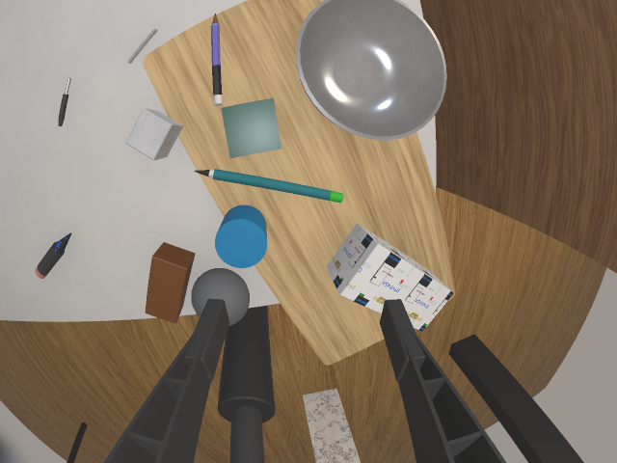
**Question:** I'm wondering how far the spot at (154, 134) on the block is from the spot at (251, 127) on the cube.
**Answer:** Around 8.1 cm, point to point.

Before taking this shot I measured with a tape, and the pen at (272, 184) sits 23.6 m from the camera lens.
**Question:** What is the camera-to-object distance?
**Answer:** About 23.6 cm, going by the photo. Is 23.6 m a typo?

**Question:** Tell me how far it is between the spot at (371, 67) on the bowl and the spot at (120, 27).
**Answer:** Around 25.7 cm, point to point.

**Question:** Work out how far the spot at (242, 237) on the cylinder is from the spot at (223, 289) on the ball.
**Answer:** Looks like 5.2 cm.

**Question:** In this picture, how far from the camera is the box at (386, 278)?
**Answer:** Roughly 23.5 cm.

